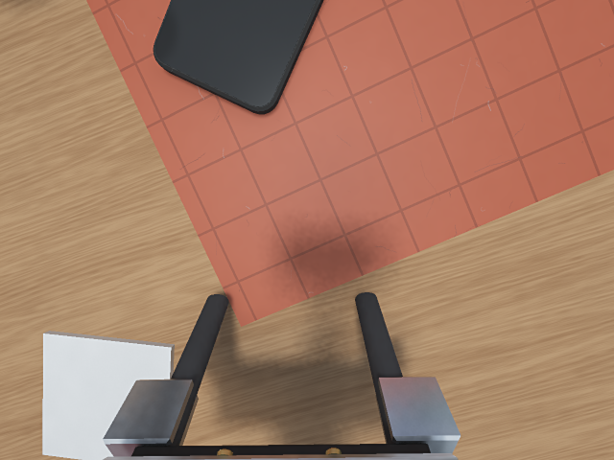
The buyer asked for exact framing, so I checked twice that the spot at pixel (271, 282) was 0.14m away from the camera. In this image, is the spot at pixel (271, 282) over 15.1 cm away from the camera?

no

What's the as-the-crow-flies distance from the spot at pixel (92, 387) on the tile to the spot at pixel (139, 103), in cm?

Straight line: 15 cm.

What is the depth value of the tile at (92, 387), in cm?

The camera is 14.6 cm from the tile at (92, 387).

